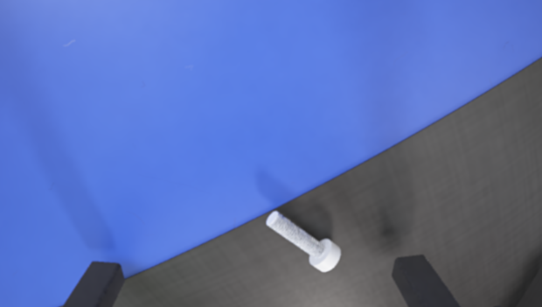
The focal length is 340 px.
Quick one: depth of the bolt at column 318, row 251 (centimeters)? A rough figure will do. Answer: 12
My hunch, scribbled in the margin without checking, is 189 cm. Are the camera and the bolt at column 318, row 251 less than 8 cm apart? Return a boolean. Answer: false
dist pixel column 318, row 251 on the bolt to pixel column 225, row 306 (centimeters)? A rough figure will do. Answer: 5
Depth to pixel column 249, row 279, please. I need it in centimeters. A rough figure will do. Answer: 13
